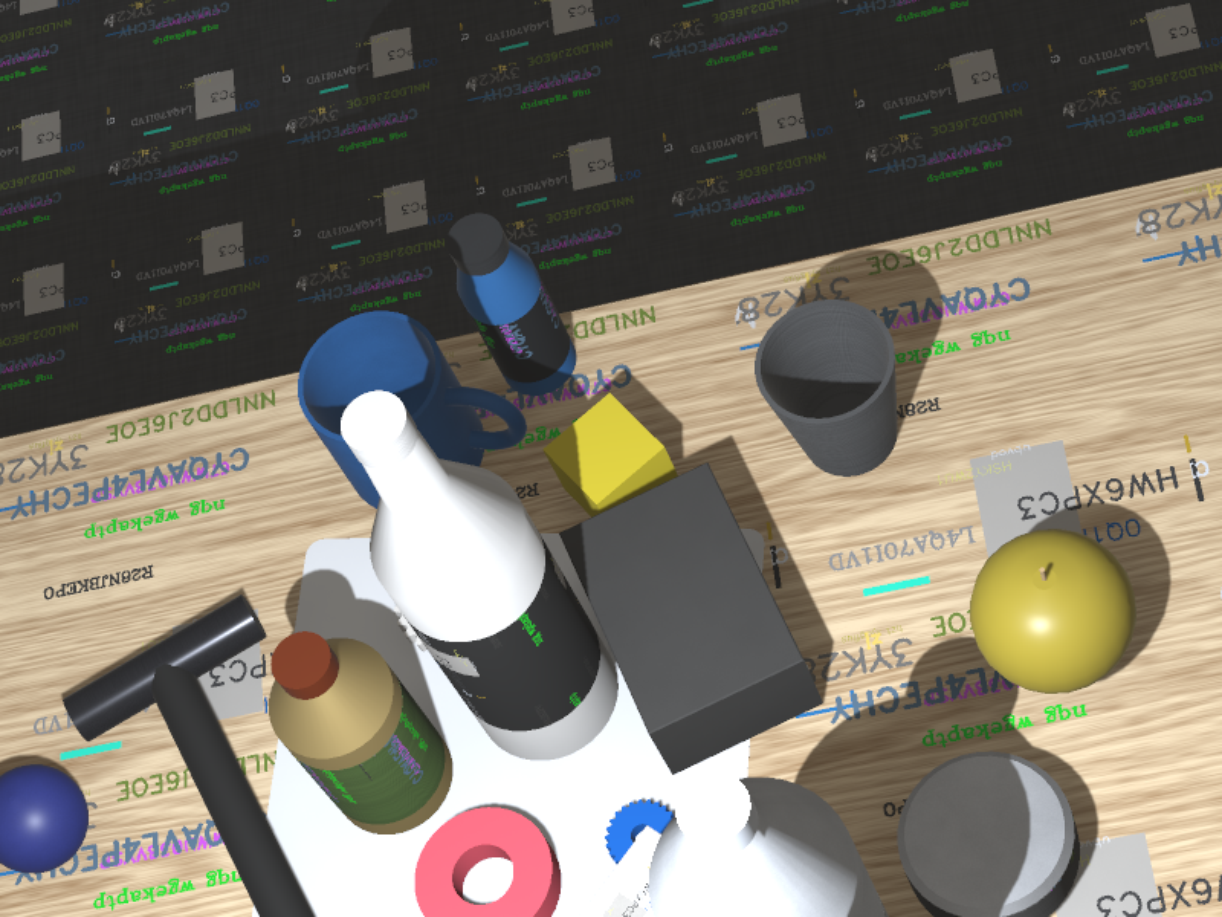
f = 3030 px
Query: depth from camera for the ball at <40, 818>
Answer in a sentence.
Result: The ball at <40, 818> sits about 155 cm away.
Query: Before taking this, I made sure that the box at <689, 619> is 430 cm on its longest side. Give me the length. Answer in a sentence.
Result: About 14 cm, going by the photo. Is 430 cm a typo?
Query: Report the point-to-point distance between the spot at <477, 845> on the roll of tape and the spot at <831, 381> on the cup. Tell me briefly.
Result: 31 cm
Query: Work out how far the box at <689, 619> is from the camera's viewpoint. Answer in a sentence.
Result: The box at <689, 619> sits about 151 cm away.
